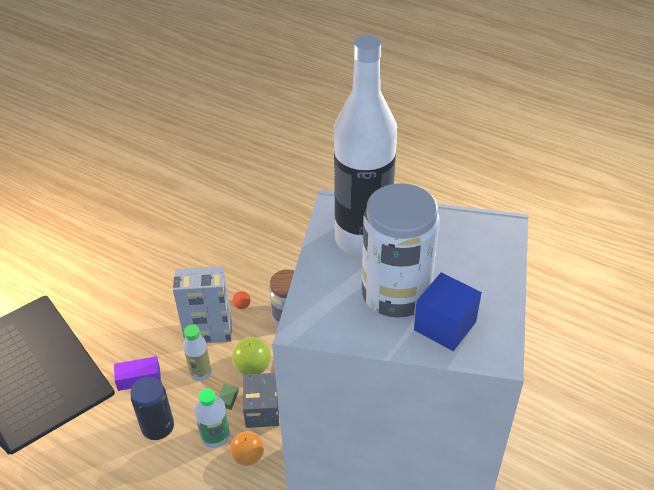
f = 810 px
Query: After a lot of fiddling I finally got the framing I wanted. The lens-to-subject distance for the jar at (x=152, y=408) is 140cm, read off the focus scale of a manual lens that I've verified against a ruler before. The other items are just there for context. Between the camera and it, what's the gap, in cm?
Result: 140cm
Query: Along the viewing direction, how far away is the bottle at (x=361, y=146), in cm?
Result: 87.6cm
